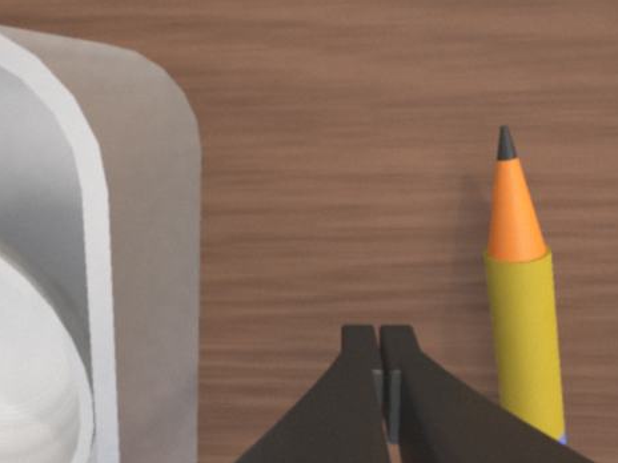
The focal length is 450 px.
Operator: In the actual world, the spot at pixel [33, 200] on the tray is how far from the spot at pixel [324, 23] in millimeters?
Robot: approximately 85mm
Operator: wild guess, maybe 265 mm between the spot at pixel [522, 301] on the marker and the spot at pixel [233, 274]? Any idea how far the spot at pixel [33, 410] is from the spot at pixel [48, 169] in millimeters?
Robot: approximately 69mm
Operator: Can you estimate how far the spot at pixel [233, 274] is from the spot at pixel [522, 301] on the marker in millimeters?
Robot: approximately 72mm
